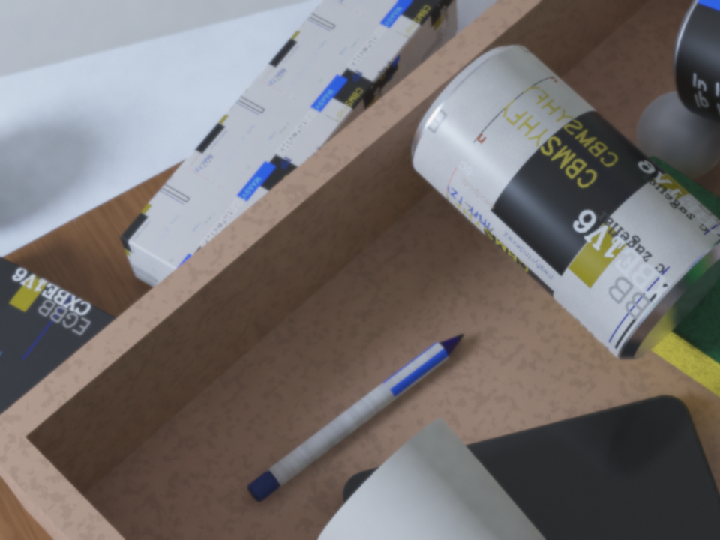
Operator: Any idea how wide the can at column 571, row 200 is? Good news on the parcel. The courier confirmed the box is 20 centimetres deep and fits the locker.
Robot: About 6 centimetres across.
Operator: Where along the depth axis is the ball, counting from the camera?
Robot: 70 centimetres or so.
